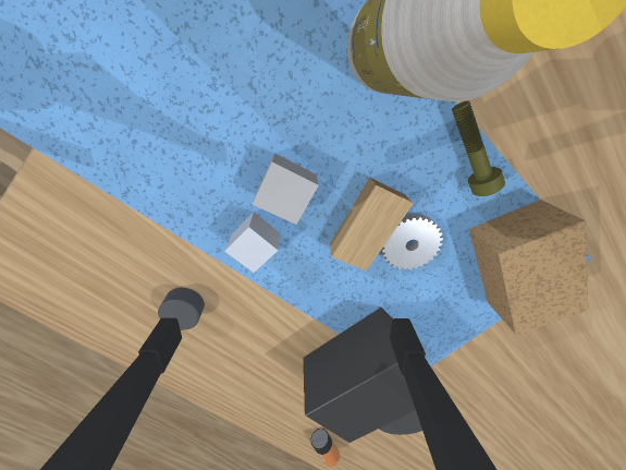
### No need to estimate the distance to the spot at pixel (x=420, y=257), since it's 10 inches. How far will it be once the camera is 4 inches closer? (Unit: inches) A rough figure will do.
6 inches.

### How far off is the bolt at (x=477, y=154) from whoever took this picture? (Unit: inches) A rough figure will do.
~8 inches.

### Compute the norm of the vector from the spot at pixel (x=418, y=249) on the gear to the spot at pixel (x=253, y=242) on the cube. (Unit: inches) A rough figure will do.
~6 inches.

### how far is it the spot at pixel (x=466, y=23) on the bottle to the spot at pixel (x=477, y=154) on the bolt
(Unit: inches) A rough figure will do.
~6 inches.

